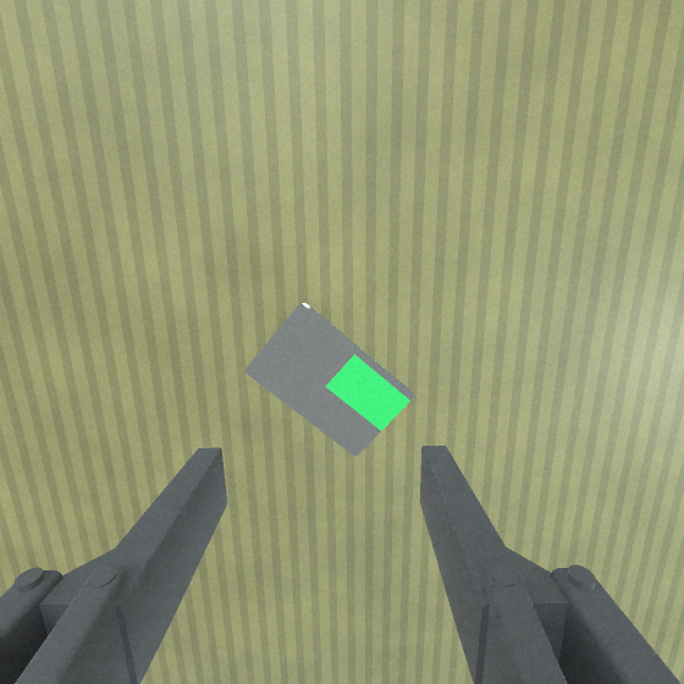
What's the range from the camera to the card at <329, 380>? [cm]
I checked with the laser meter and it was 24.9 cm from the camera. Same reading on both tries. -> 24.9 cm
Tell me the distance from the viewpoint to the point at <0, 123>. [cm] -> 21 cm
